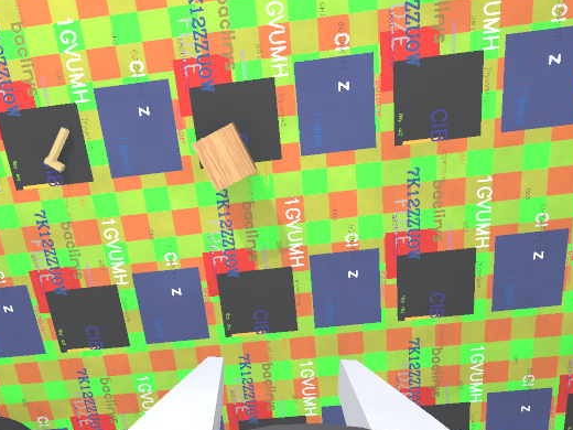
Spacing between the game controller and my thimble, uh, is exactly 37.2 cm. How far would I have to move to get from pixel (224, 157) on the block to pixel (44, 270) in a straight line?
About 19.6 cm
